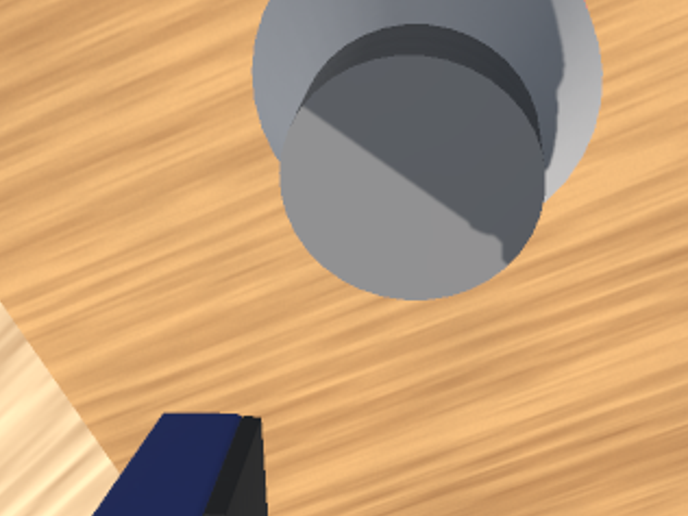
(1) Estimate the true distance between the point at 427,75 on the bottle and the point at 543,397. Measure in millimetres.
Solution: 169 mm
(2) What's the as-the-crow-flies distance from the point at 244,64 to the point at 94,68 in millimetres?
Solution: 33 mm
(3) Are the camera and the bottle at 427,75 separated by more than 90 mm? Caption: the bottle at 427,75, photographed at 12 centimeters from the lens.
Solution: Yep
